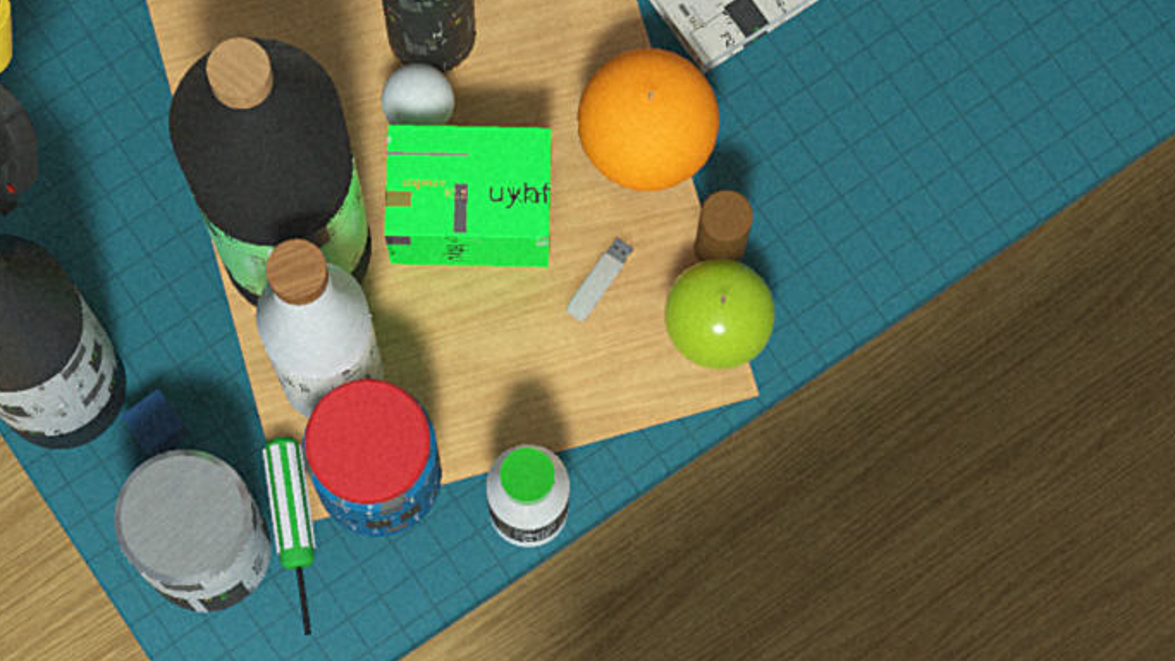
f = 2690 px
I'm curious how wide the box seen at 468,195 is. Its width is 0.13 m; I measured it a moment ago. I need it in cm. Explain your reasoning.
Actual size ≈ 13.0 cm (from the question)
So the width is 13.0 cm.
